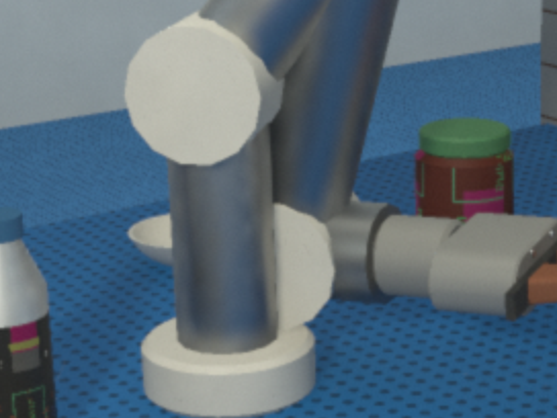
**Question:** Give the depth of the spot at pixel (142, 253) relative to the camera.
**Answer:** 138.5 centimeters

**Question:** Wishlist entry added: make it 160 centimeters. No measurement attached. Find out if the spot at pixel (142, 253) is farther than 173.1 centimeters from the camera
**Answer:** no

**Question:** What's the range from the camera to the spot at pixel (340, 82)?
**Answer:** 103.4 centimeters

